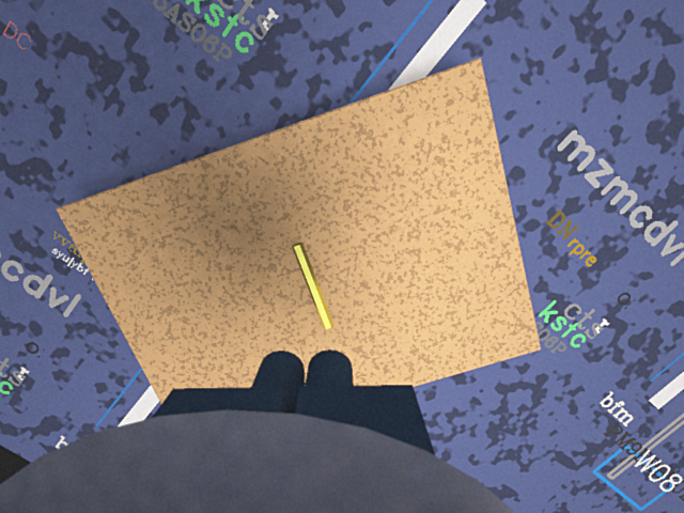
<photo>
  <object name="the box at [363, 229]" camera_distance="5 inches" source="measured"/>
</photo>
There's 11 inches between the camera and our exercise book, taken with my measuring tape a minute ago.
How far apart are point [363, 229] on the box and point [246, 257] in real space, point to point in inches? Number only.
2

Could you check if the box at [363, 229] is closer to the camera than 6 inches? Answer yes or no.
yes

